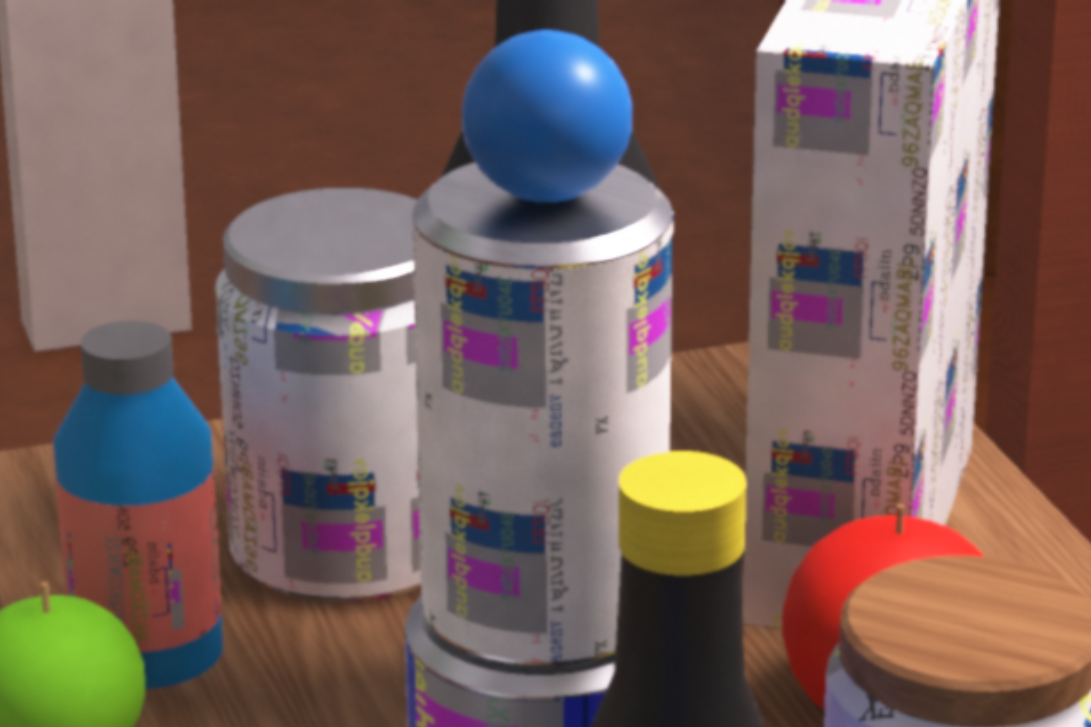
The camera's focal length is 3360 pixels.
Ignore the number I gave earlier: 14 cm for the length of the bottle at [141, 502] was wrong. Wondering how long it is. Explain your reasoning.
Depth ~ 113.6 cm
Edges: (124, 320), (149, 689)
Size in the image = sqrt((149 - 124)**2 + (689 - 320)**2) = 370 px
True size = depth * size in the image / focal length = 113.6 * 370 / 3360 = 12.5 cm
